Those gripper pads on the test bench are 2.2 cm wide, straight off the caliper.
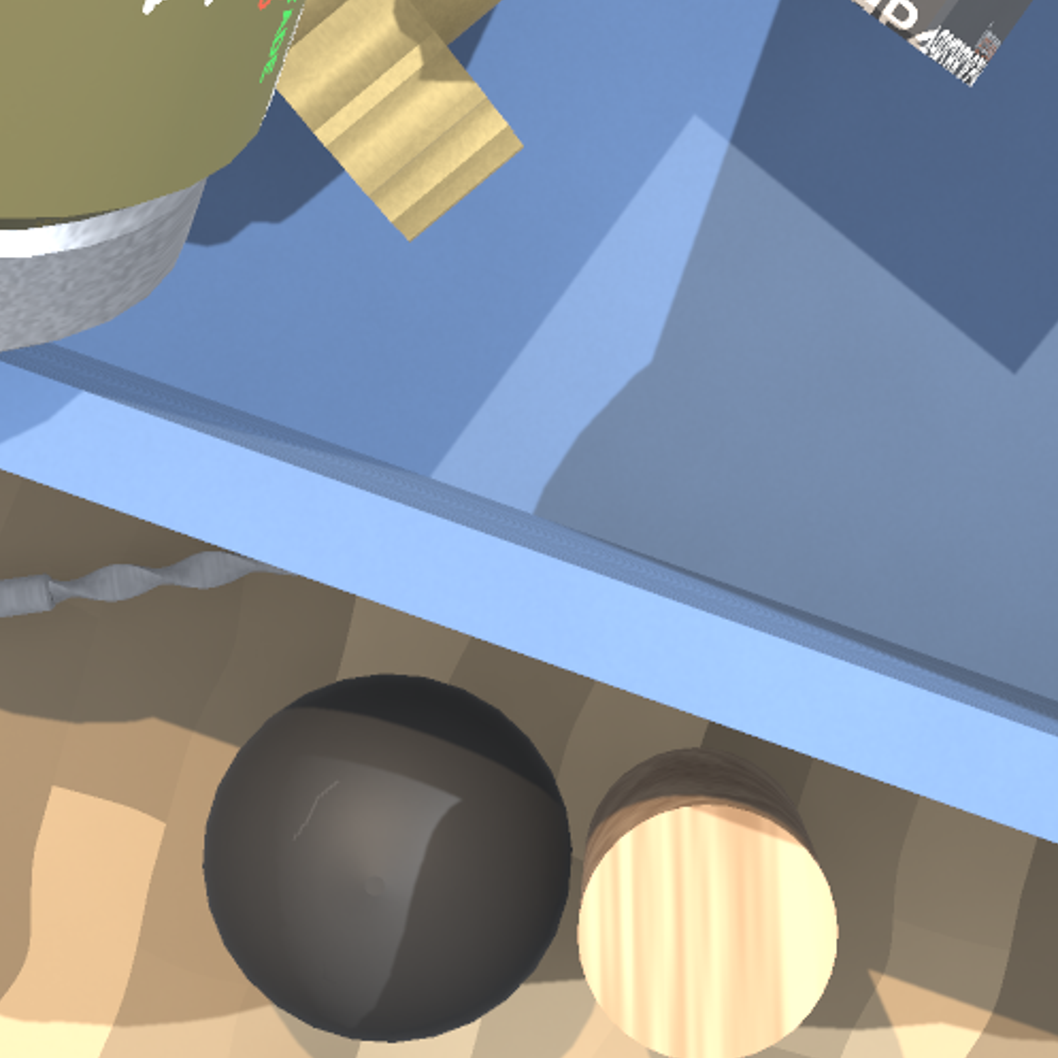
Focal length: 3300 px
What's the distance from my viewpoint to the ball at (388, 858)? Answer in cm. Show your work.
True size ≈ 4.2 cm
Edge pixels: (235, 960), (541, 756)
Apparent size = √((541 - 235)² + (960 - 756)²) = 368 px
Depth = focal length × true size / apparent size = 3300 × 4.2 / 368 = 37.7 cm
